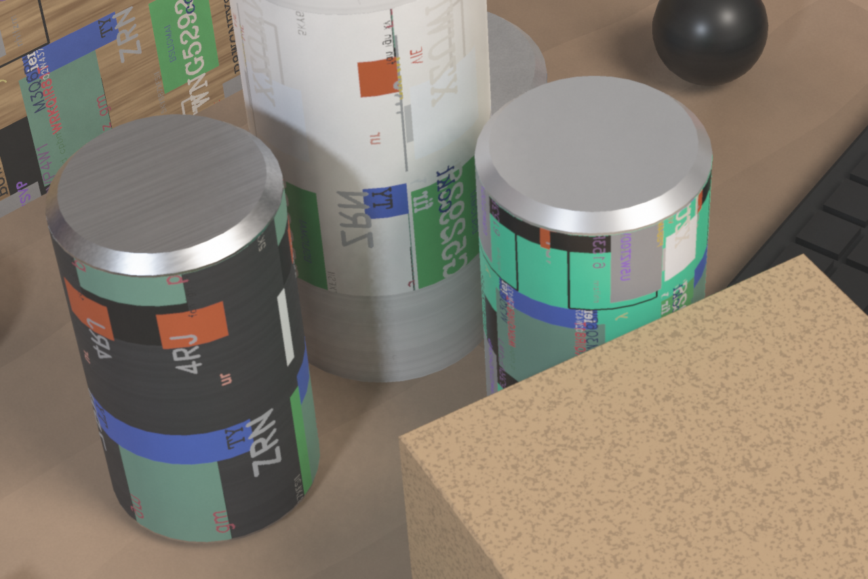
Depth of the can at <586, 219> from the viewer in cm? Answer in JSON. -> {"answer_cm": 55.8}
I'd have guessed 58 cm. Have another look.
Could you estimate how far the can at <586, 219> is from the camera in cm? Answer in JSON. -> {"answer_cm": 55.8}
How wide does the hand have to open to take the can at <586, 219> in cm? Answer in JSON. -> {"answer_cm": 6.4}
